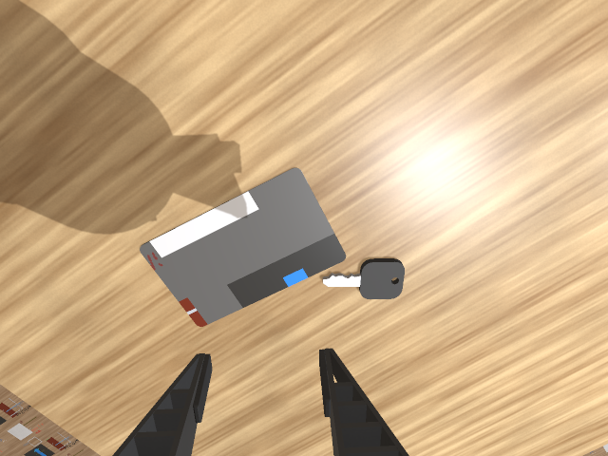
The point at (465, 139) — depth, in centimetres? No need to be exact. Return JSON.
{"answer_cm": 20}
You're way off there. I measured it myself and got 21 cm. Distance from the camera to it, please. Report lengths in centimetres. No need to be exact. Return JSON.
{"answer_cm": 21}
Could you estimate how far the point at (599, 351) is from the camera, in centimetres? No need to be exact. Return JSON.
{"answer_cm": 27}
